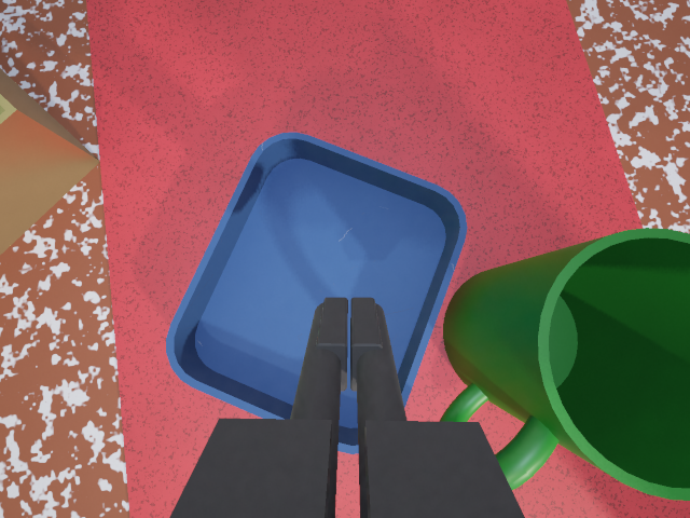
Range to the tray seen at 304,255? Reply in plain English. The tray seen at 304,255 is at a depth of 18.6 cm.
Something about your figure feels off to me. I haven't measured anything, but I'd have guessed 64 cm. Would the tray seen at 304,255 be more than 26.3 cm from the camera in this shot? No
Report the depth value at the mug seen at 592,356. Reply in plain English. Along the camera's viewing axis, the mug seen at 592,356 is 16.6 cm out.
